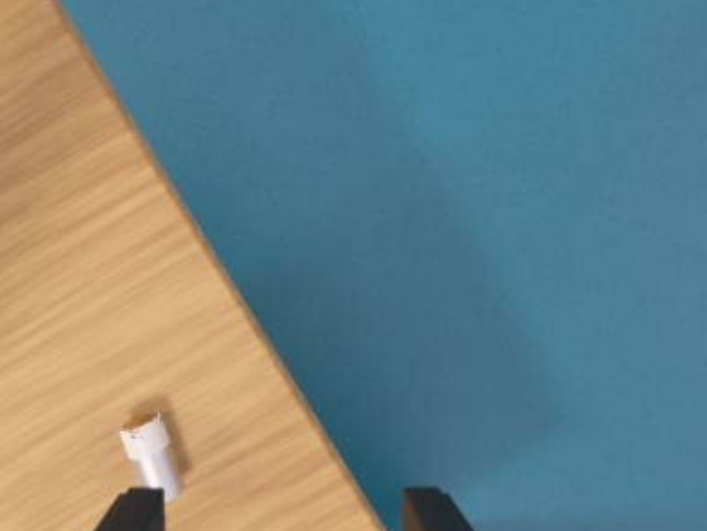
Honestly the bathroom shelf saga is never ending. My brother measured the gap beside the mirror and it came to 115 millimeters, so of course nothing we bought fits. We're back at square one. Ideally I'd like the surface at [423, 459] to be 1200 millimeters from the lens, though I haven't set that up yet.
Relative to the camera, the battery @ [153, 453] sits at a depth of 336 millimeters.
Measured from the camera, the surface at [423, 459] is 1099 millimeters away.
